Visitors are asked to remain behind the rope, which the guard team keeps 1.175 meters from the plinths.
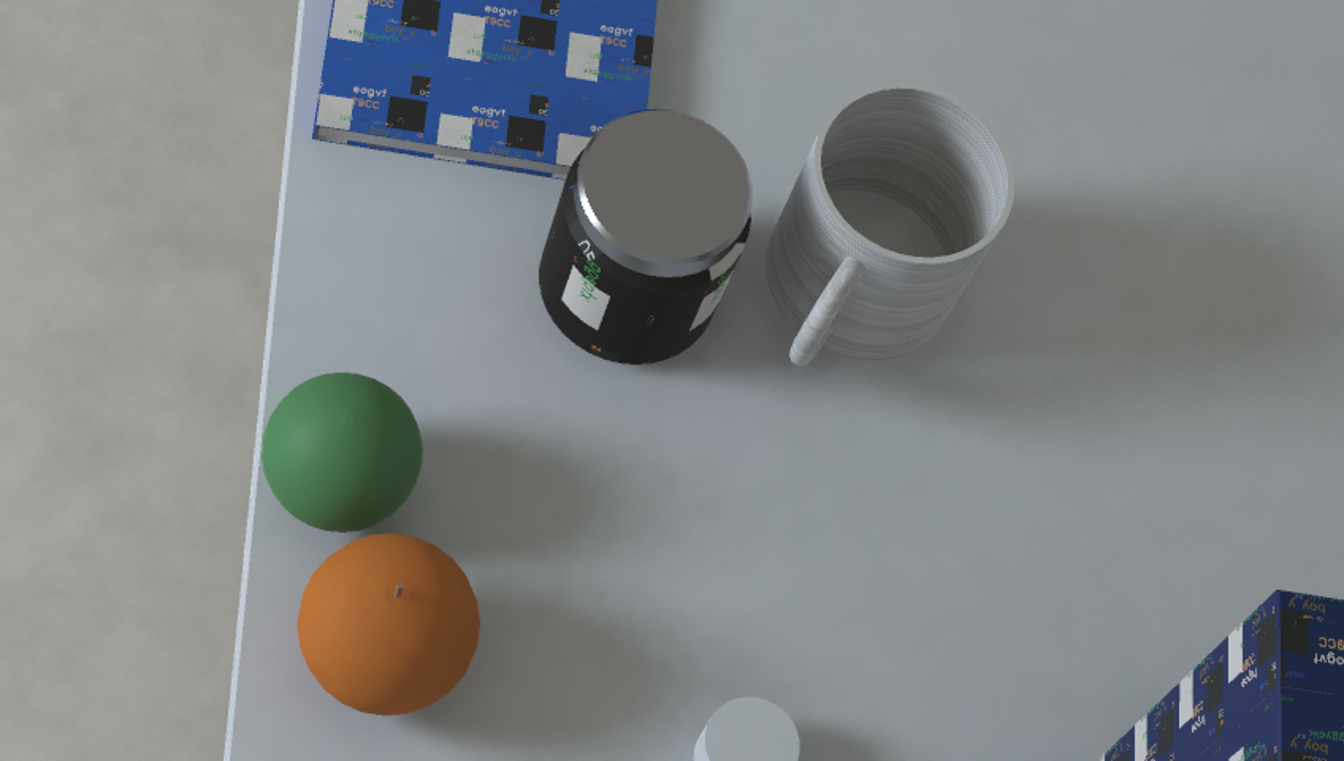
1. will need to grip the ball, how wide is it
About 0.065 meters
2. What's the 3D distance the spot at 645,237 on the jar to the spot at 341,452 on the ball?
About 0.155 meters
